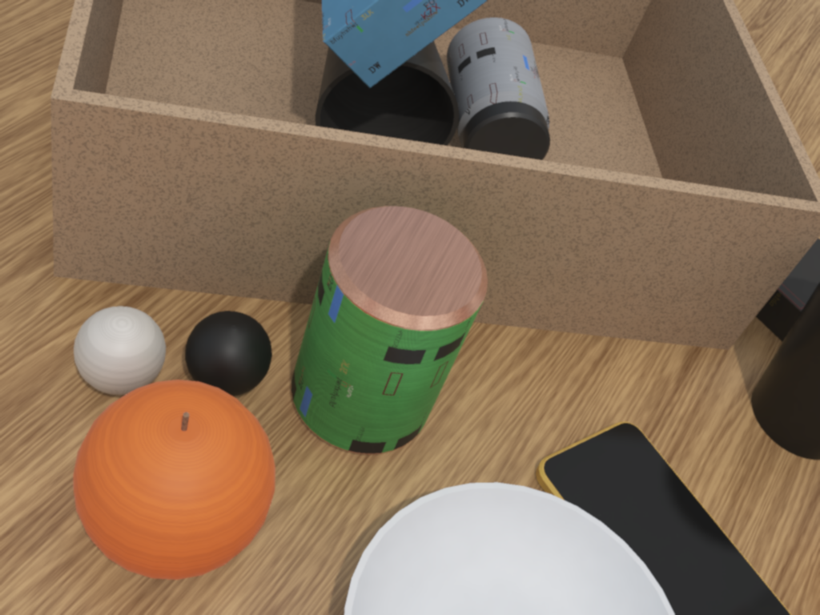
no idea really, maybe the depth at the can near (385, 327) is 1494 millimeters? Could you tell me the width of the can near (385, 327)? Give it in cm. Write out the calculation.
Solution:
Depth ≈ 46.2 cm
Edge pixels: (311, 310), (459, 352)
Span in pixels = sqrt((459 - 311)^2 + (352 - 310)^2) = 154 px
Focal length ≈ 1000 px
Actual span = depth * span in pixels / focal length = 46.2 * 154 / 1000 = 7.1 cm
